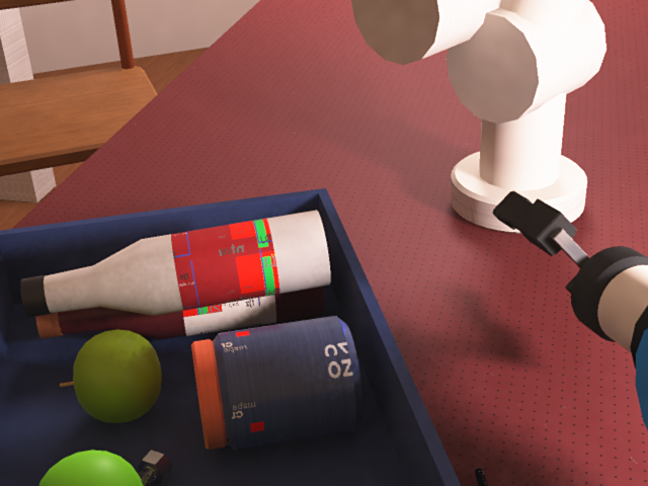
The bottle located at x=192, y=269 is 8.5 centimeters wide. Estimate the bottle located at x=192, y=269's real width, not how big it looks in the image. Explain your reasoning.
Actual size = 8.5 cm (given)
No estimate is needed, so the answer is 8.5 cm.
